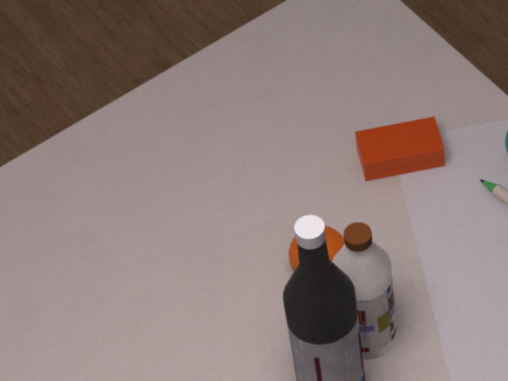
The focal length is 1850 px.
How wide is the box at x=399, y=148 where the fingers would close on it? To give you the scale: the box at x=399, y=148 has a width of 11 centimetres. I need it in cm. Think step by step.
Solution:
True span = 11.0 cm, as given
There's nothing to calculate: the width is 11.0 cm.
